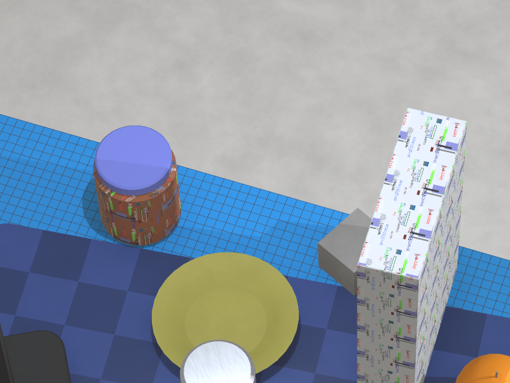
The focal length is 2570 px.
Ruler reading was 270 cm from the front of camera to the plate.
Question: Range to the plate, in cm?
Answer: According to the information above, 270 cm.

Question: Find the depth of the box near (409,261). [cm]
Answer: Depth: 241 cm.

